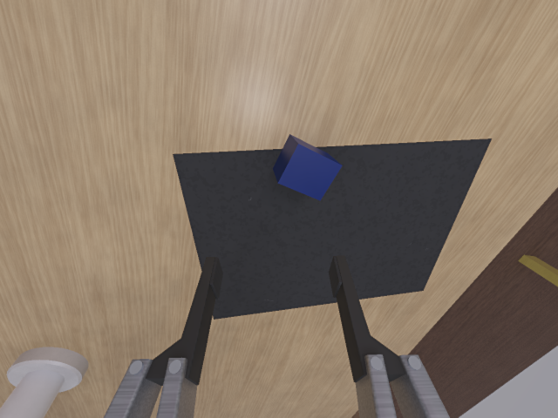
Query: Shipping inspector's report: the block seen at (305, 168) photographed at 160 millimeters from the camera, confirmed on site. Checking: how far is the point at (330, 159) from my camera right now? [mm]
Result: Around 160 millimeters
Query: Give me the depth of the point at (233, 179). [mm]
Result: Around 189 millimeters
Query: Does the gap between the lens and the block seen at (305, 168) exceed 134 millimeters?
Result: Yes
